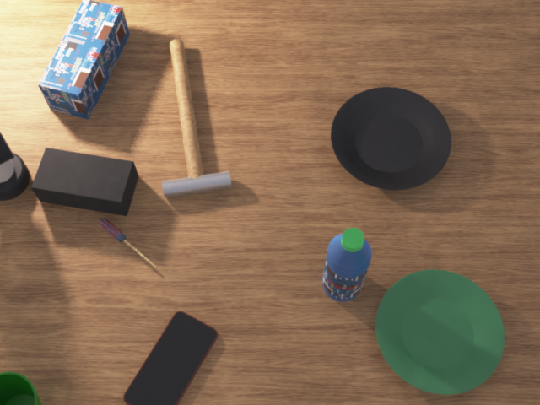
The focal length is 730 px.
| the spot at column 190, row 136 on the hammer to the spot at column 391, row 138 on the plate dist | 339 millimeters |
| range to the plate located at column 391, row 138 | 1229 millimeters |
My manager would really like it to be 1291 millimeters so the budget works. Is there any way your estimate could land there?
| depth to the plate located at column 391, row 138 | 1229 millimeters |
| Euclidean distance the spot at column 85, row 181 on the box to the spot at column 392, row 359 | 543 millimeters |
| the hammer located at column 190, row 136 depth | 1208 millimeters |
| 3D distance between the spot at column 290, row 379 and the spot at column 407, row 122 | 482 millimeters |
